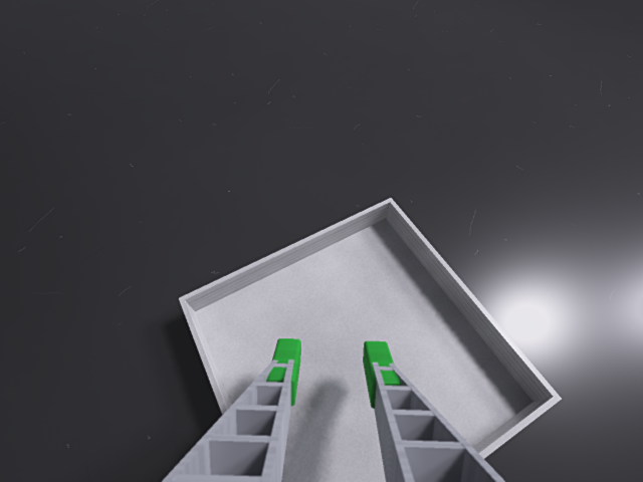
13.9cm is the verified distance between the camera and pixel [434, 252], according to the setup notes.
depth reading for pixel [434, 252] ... 13.9cm
